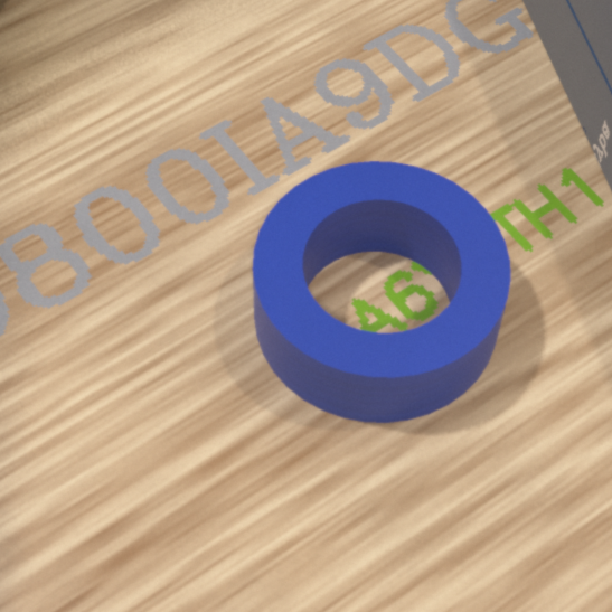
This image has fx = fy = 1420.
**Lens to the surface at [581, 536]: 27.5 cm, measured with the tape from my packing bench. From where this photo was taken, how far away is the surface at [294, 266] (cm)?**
28.4

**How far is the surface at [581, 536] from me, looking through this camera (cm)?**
27.5

